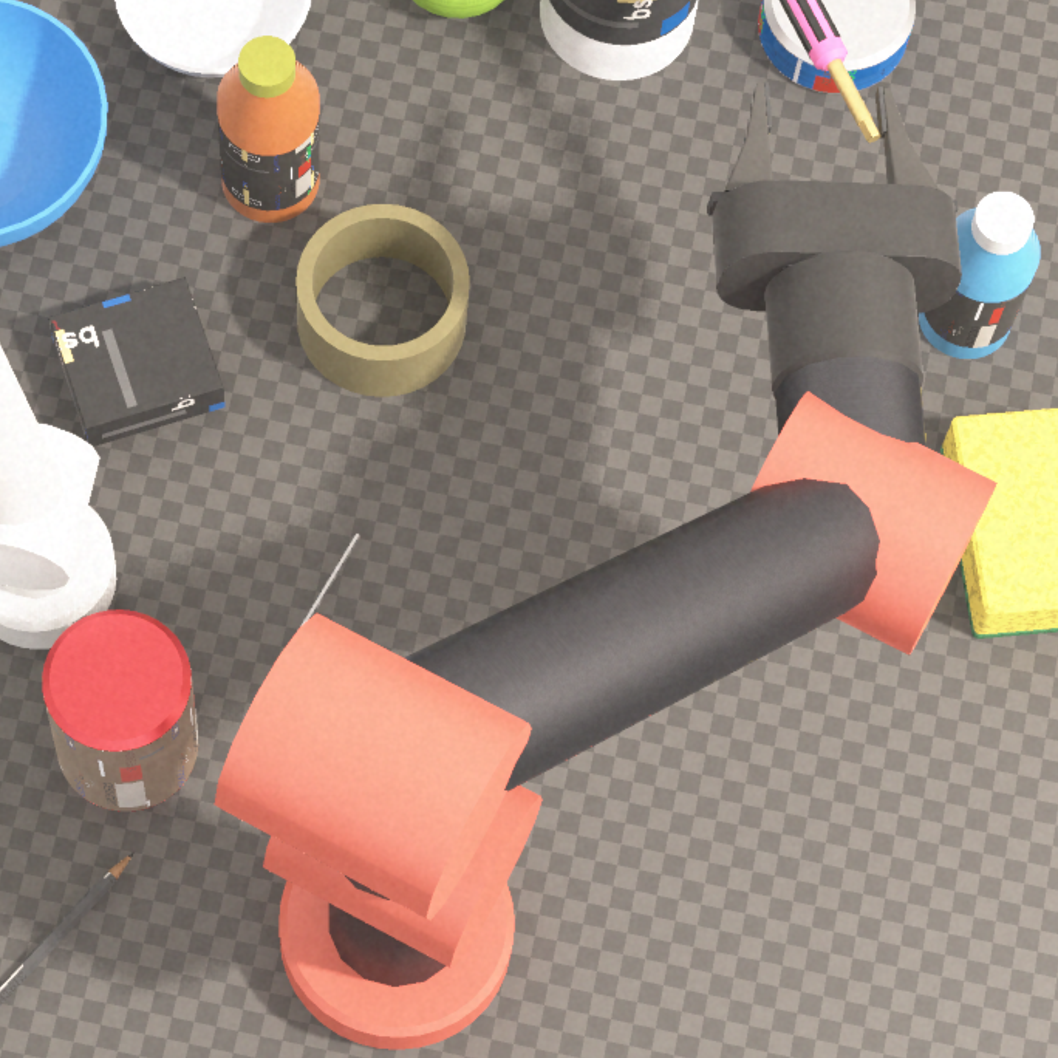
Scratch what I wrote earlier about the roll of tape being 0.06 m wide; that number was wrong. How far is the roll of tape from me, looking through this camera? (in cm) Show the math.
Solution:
Real size ≈ 9.1 cm
Edge pixels: (297, 300), (467, 300)
Apparent size = 467 - 297 = 170 px
Focal length ≈ 3500 px
Depth = focal length × real size / apparent size = 3500 × 9.1 / 170 = 187.4 cm
